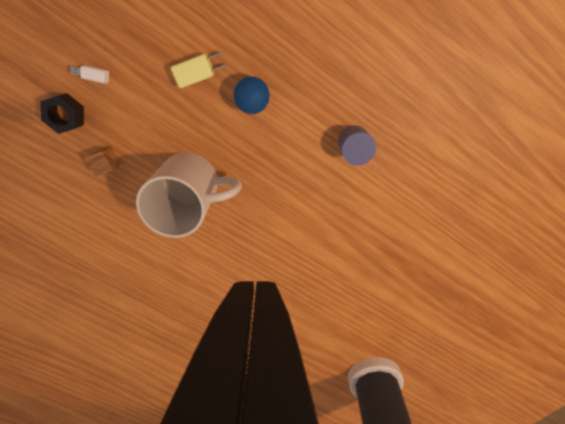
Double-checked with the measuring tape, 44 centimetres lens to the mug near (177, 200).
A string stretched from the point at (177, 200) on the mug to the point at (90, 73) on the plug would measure 16.6 centimetres.
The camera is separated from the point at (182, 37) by 36 centimetres.
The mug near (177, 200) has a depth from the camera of 44 centimetres.
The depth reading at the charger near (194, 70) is 35.8 centimetres.
